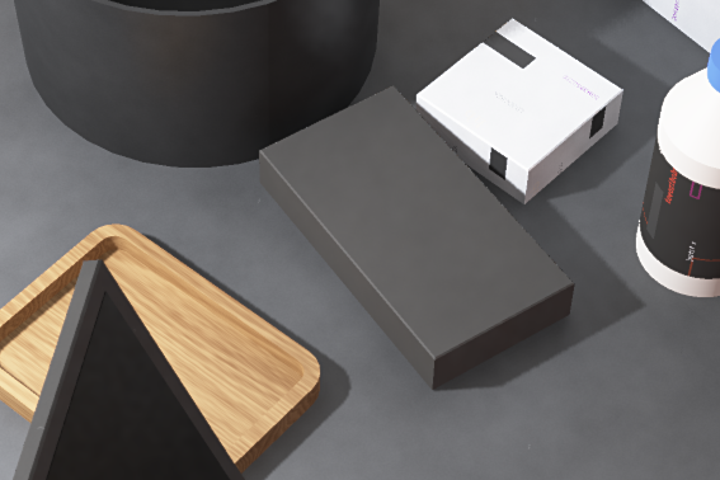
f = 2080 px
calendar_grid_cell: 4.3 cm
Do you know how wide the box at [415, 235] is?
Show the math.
Depth ≈ 103.9 cm
Opposite edges: (348, 287), (478, 179)
Apparent size = √((478 - 348)² + (287 - 179)²) = 169 px
Physical size = depth · apparent size / focal length = 103.9 · 169 / 2080 = 8.4 cm
